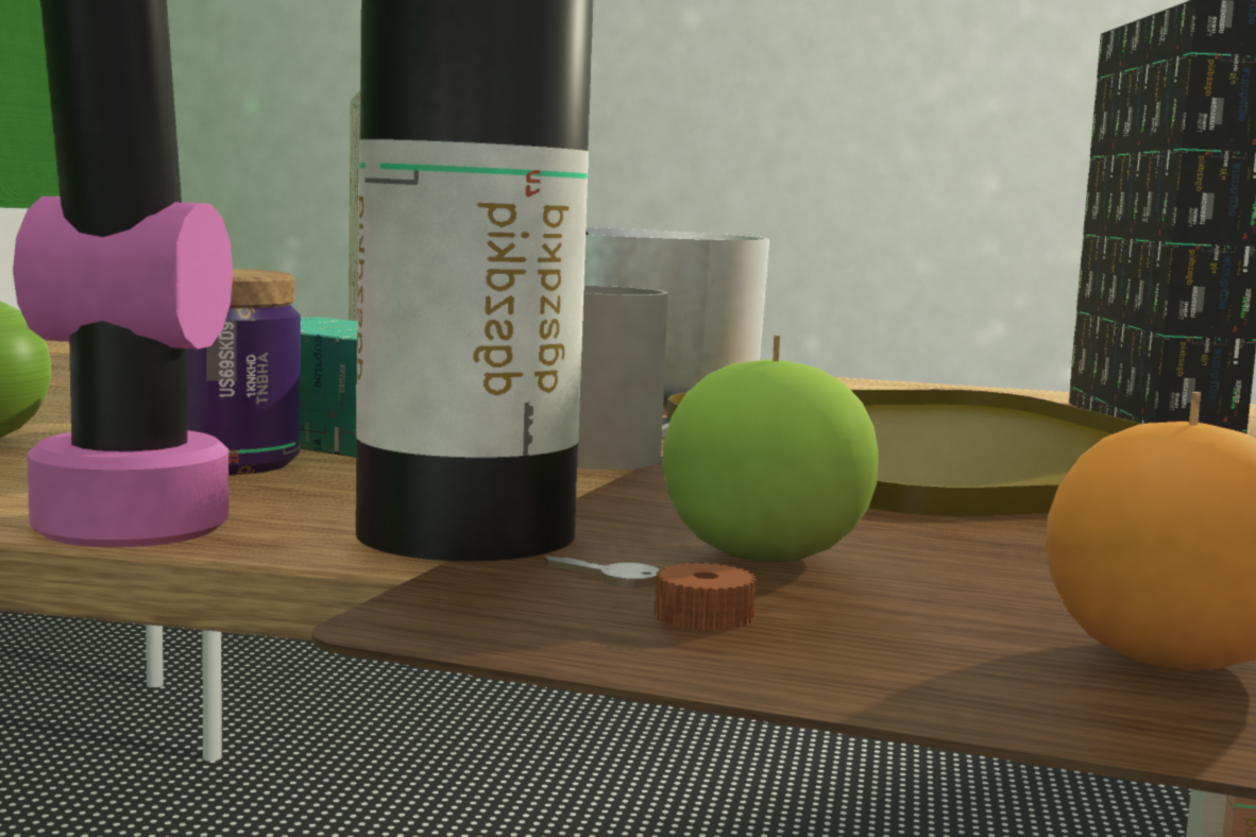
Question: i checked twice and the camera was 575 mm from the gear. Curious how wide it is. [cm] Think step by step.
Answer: Distance from the camera = 57.5 cm (as stated)
Endpoints: (655, 596), (753, 596)
Size in the image = 753 - 655 = 98 px
Focal length ≈ 1440 px
Actual size = distance from the camera * size in the image / focal length = 57.5 * 98 / 1440 = 3.9 cm
